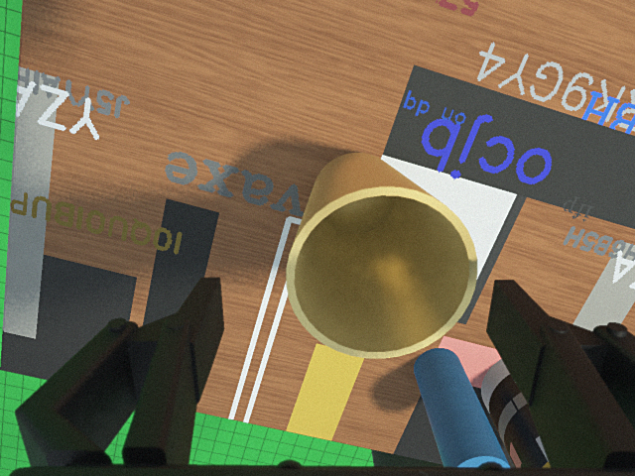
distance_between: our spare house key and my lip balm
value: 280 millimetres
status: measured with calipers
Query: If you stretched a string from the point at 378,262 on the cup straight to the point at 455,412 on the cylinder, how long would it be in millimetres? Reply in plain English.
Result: Estimated: 90 millimetres.
